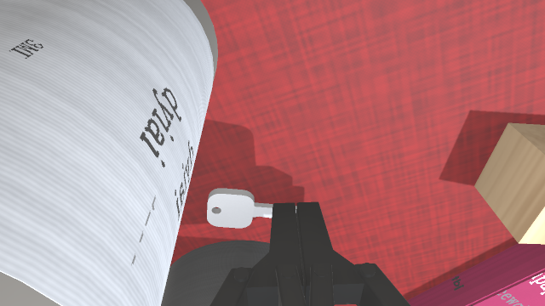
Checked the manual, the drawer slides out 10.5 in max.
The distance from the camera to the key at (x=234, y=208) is 5.9 in.
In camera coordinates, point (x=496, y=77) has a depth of 4.9 in.
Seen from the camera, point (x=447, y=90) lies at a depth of 5 in.
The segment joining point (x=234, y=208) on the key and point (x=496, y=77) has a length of 4.3 in.
